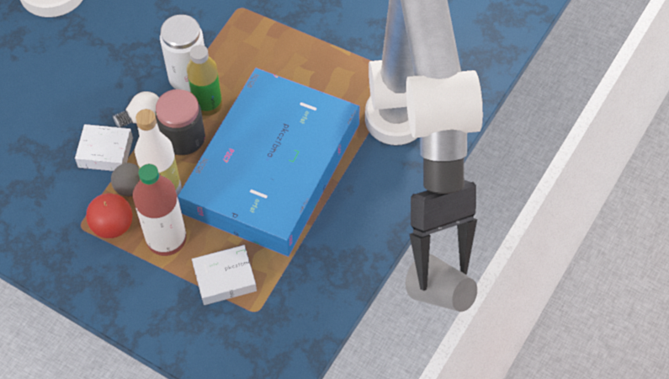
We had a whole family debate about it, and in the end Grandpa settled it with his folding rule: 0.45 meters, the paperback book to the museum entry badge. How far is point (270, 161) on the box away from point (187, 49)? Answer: 0.24 meters
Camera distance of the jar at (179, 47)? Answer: 2.02 meters
